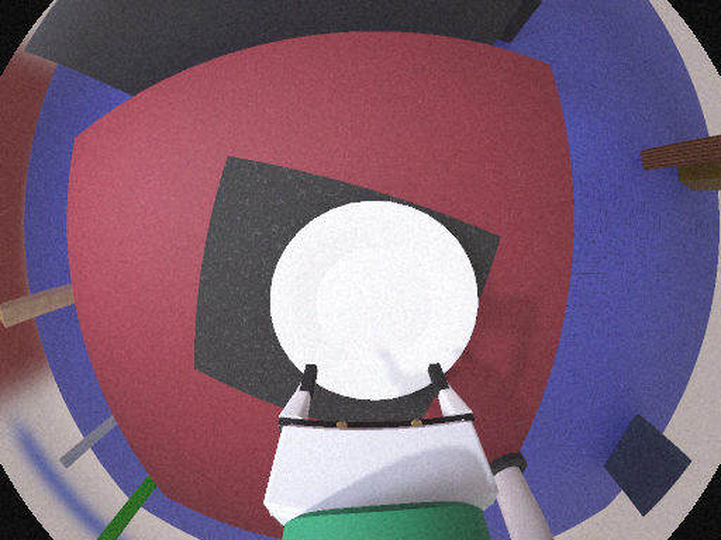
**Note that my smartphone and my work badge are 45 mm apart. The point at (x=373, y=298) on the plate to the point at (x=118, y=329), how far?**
It's about 452 mm.

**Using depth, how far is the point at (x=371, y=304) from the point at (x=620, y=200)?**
Around 1622 mm.

